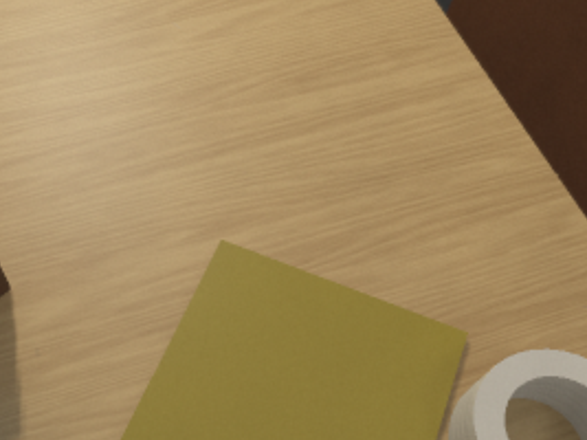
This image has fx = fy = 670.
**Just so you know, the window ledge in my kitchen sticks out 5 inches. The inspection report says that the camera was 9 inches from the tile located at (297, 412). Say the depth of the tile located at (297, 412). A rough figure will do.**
9 inches

